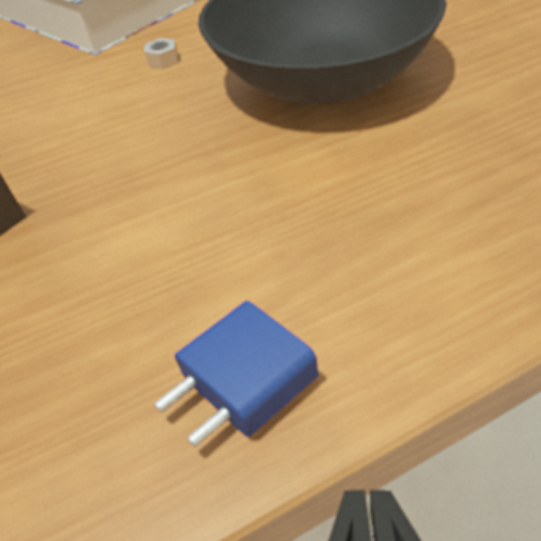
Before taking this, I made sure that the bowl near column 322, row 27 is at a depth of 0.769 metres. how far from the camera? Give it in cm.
Depth: 76.9 centimeters.
